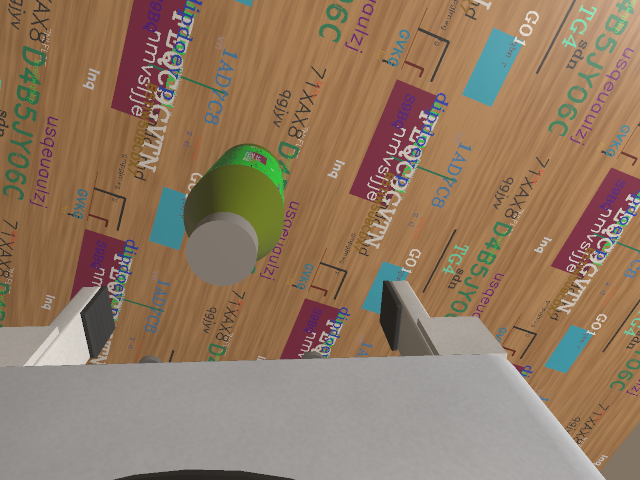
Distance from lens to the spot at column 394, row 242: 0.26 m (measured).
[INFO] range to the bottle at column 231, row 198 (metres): 0.14
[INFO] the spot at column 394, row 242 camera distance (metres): 0.26
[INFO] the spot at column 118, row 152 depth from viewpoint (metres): 0.226
